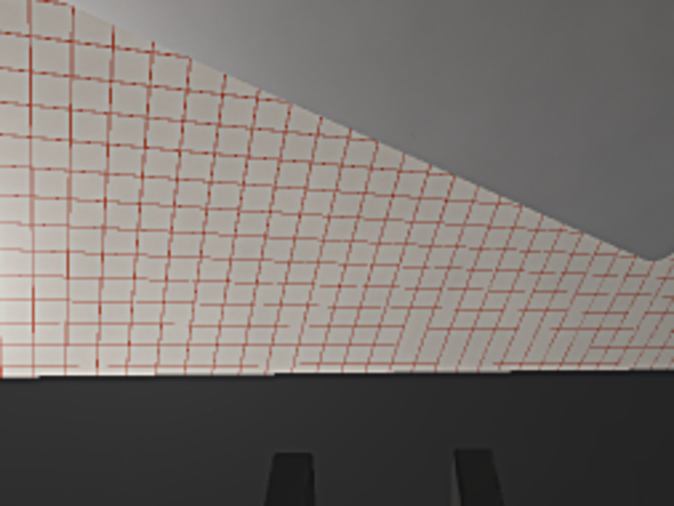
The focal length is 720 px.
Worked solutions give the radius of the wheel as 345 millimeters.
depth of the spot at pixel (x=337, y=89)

374 millimeters

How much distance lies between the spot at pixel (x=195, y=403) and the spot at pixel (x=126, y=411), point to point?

147 millimeters

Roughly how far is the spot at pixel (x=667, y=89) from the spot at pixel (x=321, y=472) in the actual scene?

1688 millimeters

